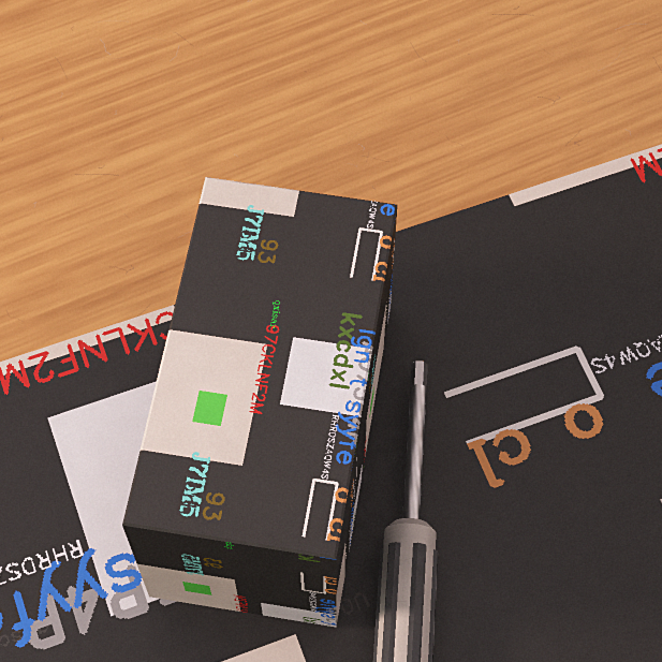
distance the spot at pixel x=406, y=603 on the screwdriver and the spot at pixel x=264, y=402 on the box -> 9 centimeters.
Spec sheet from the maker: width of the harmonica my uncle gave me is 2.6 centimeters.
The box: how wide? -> 7.1 centimeters.
